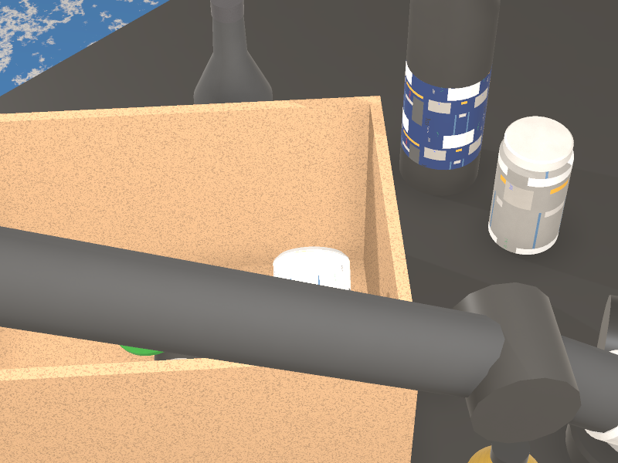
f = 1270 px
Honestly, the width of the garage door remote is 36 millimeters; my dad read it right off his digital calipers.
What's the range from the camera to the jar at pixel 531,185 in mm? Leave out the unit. 1251
